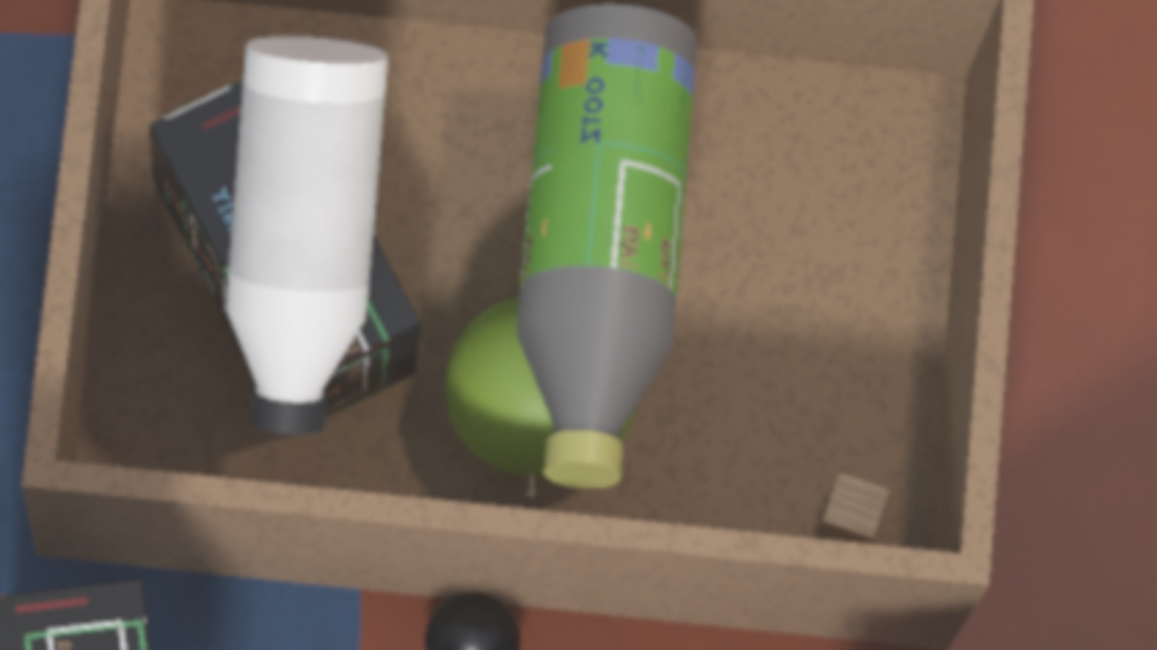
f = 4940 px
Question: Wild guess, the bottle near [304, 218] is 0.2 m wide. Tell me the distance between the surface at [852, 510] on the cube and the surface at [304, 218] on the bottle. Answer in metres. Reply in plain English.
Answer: About 0.28 m.

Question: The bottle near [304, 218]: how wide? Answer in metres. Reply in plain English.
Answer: roughly 0.06 m

